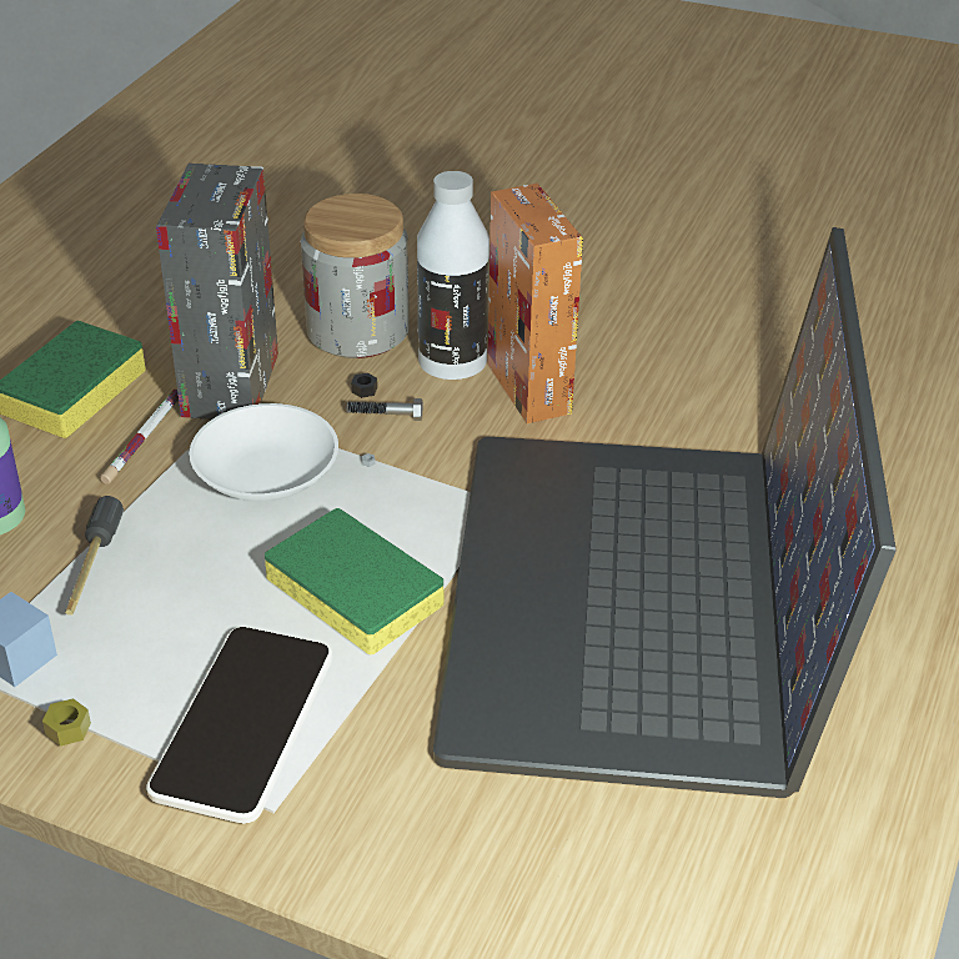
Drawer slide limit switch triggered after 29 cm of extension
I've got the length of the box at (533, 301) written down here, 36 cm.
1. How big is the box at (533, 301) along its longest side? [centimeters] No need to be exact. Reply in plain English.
The true length of the box at (533, 301), not its pixel size, is 36 cm.
